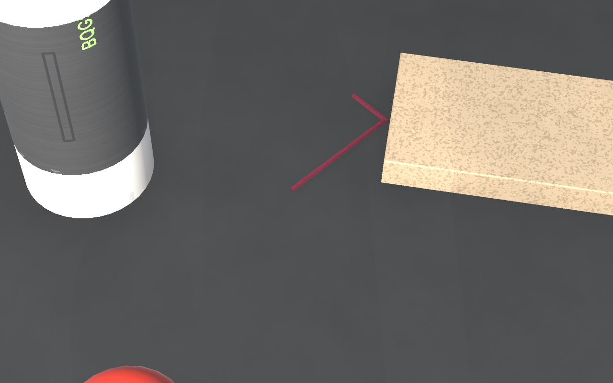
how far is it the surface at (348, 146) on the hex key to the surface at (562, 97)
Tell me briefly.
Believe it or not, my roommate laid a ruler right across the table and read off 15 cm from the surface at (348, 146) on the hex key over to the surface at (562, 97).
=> Straight line: 15 cm.
